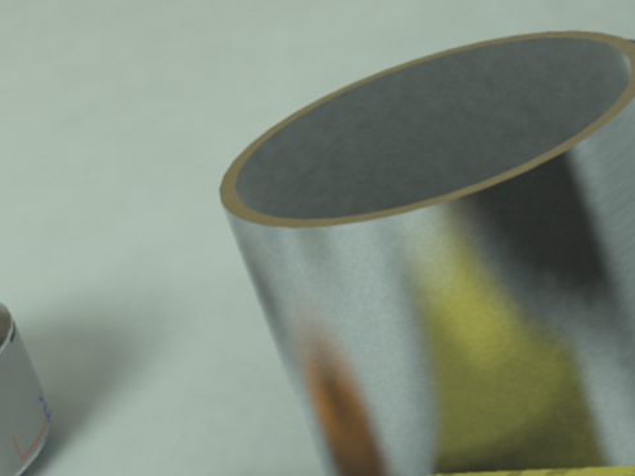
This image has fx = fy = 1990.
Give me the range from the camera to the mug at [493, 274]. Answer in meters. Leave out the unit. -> 0.319
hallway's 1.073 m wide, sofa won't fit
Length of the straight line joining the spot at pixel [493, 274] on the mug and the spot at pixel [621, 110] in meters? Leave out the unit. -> 0.035
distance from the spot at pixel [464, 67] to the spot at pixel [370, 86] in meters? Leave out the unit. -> 0.018
